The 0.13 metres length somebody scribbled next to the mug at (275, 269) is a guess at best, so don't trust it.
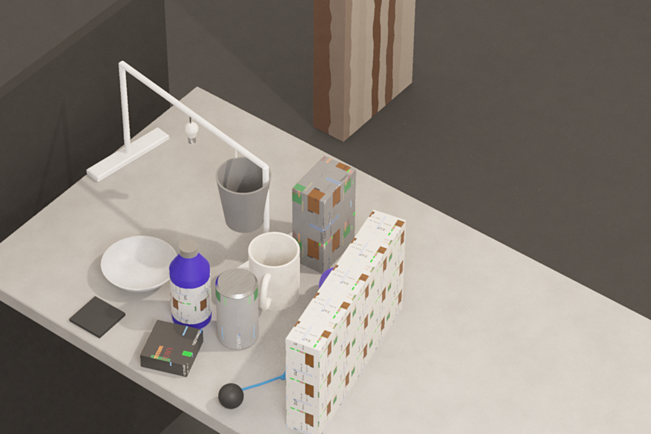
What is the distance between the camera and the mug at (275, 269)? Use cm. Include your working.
True span ~ 12.5 cm
Edge pixels: (273, 232), (273, 310)
Span in the image = 310 - 232 = 78 px
Focal length ~ 2260 px
Distance from the camera = focal length * true span / span in the image = 2260 * 12.5 / 78 = 362.2 cm
